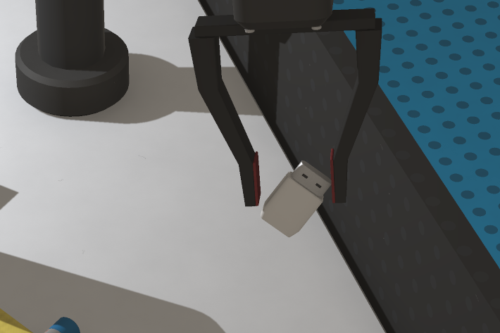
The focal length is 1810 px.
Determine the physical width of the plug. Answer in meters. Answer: 0.024
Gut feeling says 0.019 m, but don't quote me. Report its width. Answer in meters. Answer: 0.024
